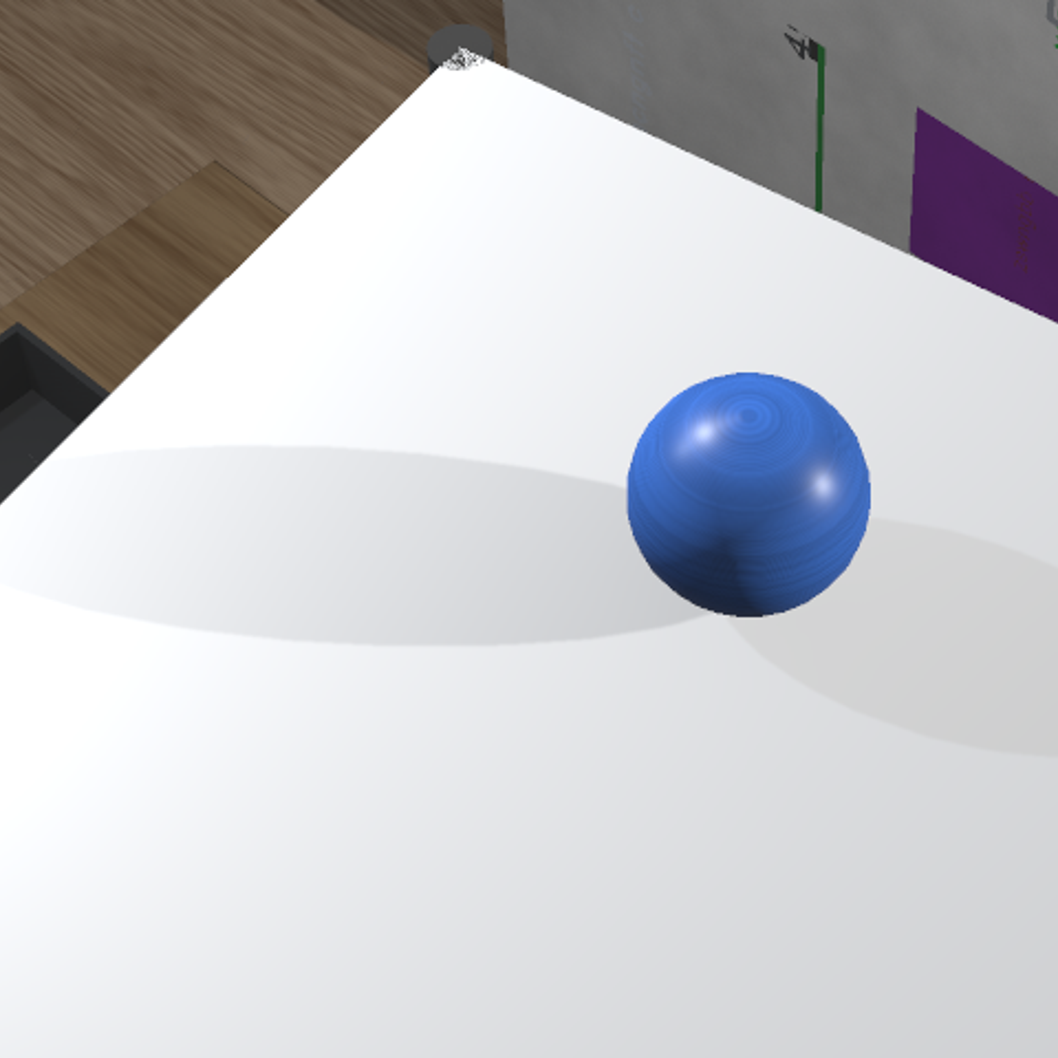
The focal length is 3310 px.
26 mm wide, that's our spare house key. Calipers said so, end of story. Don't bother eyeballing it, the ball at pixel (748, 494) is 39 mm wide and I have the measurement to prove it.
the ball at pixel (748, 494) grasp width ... 39 mm
